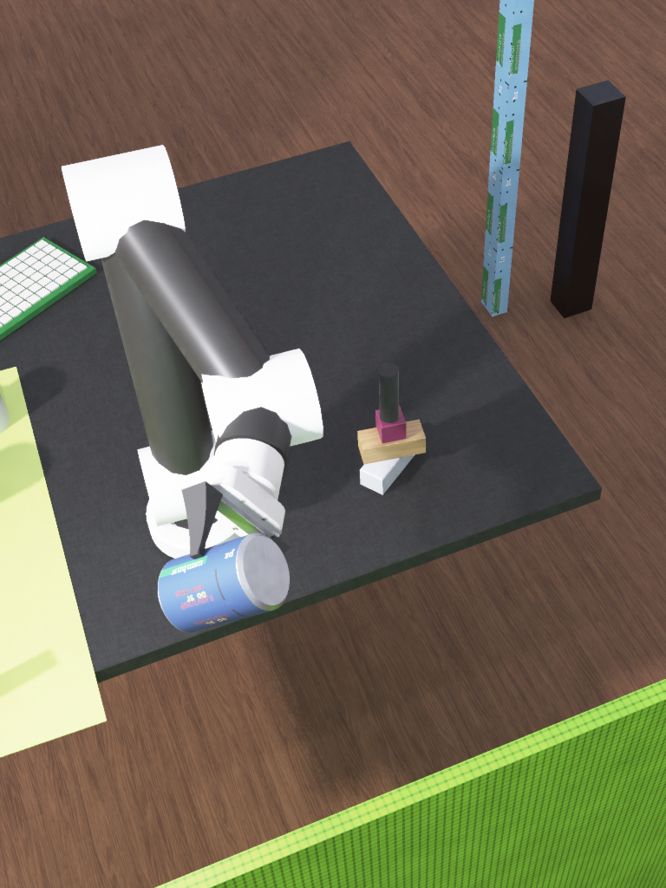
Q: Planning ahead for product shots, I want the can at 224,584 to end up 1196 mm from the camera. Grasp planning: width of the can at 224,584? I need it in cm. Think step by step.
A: Depth ≈ 107.1 cm
Edge pixels: (211, 546), (235, 620)
Size in the image = sqrt((235 - 211)^2 + (620 - 546)^2) = 78 px
Focal length ≈ 1140 px
Physical size = depth * size in the image / focal length = 107.1 * 78 / 1140 = 7.3 cm
